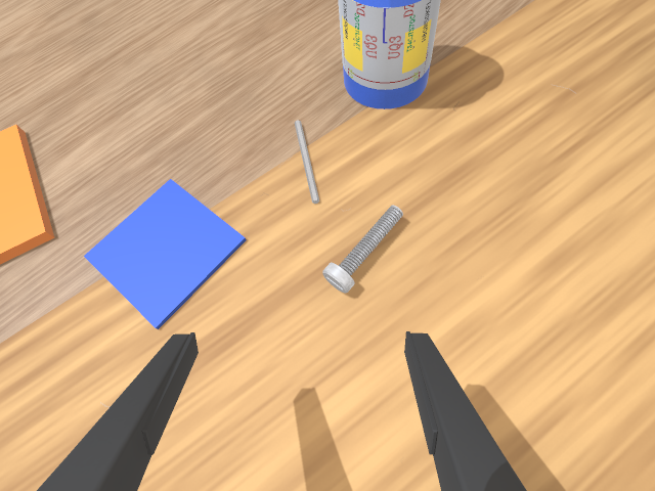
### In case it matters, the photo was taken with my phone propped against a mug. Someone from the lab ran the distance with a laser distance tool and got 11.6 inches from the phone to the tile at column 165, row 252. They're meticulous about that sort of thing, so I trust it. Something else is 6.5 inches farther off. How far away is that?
18.1 inches

